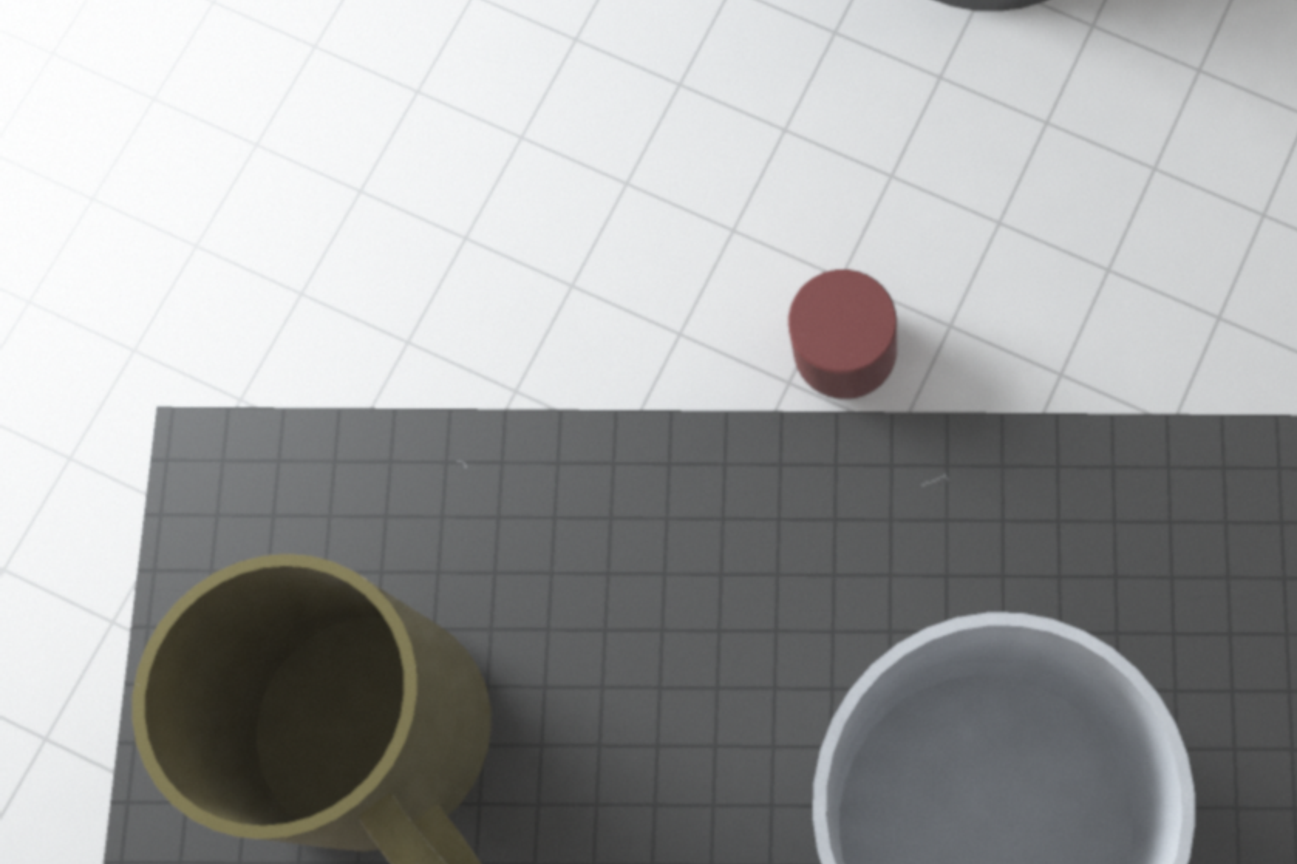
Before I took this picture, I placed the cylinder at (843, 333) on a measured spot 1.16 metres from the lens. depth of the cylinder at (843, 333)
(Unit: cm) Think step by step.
Distance from the camera = 116.0 cm (as stated)
Answer: 116.0 cm
